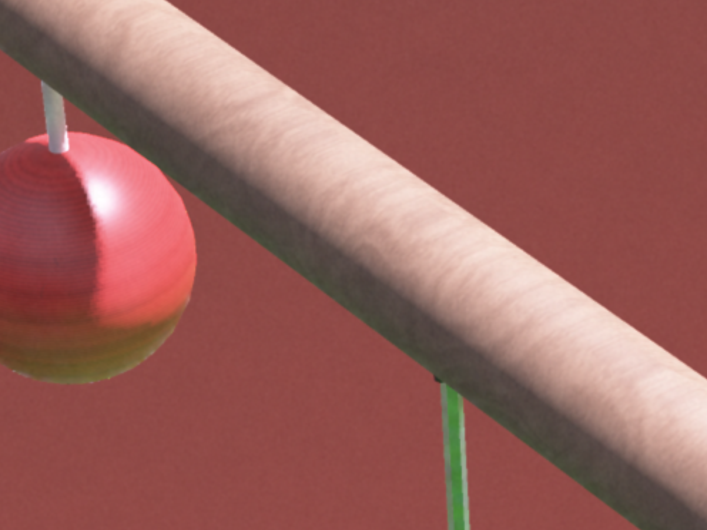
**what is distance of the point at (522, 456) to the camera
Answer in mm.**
2642 mm

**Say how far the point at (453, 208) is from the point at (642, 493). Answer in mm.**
67 mm

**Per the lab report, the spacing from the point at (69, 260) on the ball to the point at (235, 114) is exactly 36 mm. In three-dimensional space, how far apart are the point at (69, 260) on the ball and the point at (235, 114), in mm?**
36 mm

